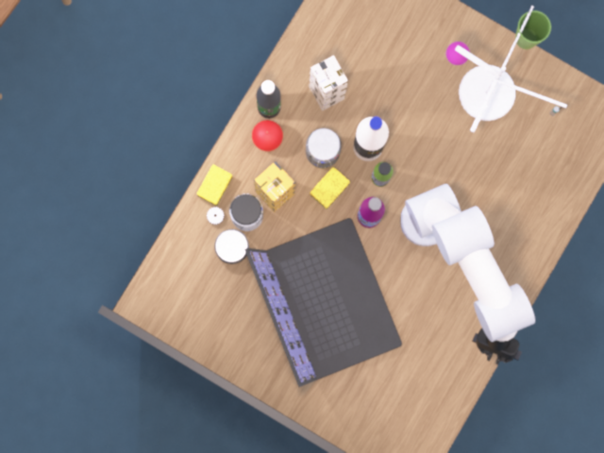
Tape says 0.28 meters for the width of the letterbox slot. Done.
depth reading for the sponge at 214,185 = 3.38 meters
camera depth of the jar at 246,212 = 3.29 meters
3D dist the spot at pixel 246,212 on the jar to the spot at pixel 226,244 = 0.12 meters
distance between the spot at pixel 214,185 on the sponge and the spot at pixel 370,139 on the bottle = 0.43 meters
